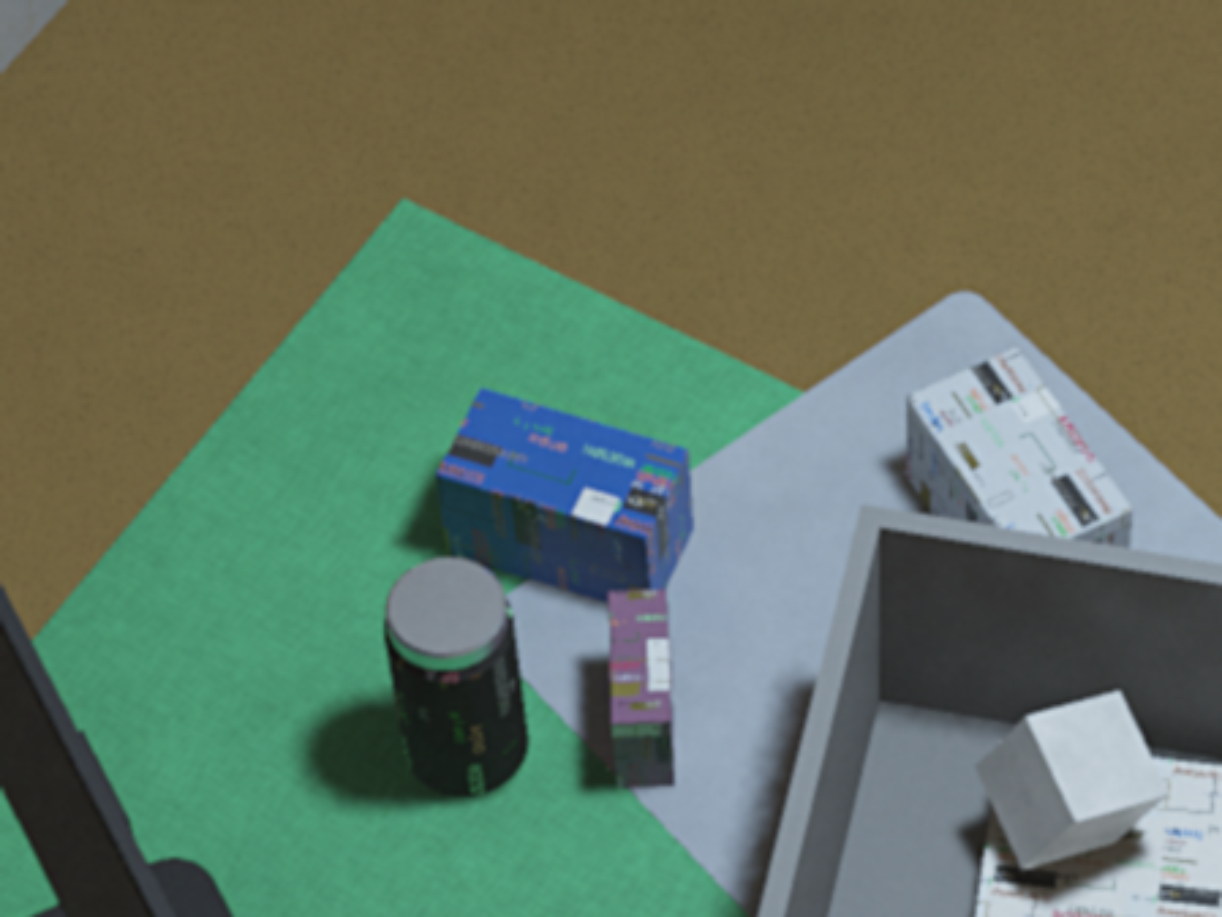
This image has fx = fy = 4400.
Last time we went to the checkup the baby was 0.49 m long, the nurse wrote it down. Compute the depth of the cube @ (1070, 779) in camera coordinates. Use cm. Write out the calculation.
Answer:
Physical size ≈ 8.5 cm
Opposite edges: (996, 814), (1144, 745)
Size in the image = √((1144 − 996)² + (814 − 745)²) = 163 px
Distance from the camera = focal length × physical size / size in the image = 4400 × 8.5 / 163 = 229.4 cm
